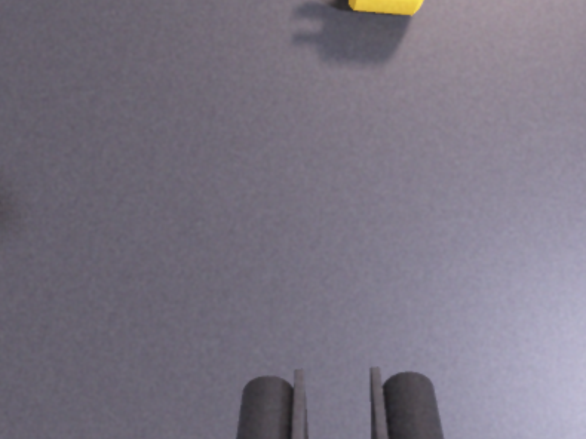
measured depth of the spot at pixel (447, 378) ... 330 millimetres
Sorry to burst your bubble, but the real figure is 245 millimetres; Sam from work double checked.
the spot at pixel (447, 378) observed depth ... 245 millimetres
